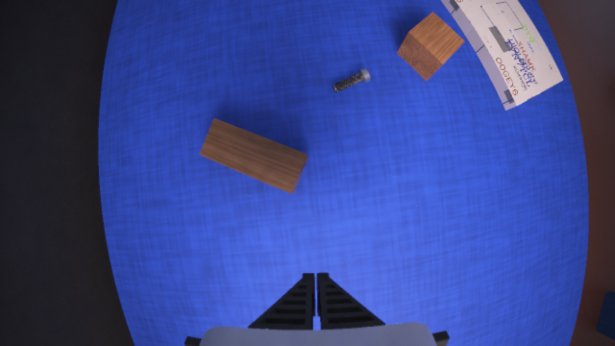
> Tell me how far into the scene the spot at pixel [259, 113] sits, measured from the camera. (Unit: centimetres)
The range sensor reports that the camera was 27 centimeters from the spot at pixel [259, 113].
No need to estimate: it's 27 centimeters.
